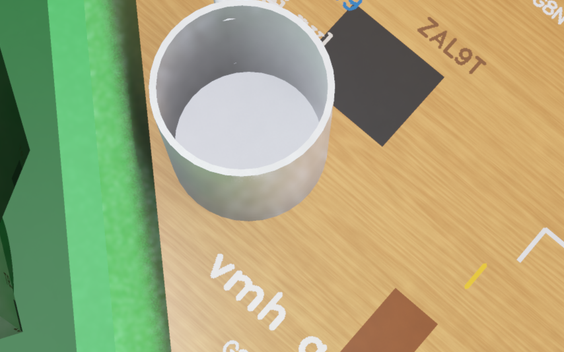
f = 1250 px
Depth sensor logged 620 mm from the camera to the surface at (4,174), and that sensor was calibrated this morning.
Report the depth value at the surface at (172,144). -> 610 mm.
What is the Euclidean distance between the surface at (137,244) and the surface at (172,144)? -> Straight line: 60 mm.
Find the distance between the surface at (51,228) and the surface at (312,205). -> 147 mm
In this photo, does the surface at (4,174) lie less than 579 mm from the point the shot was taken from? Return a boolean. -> False
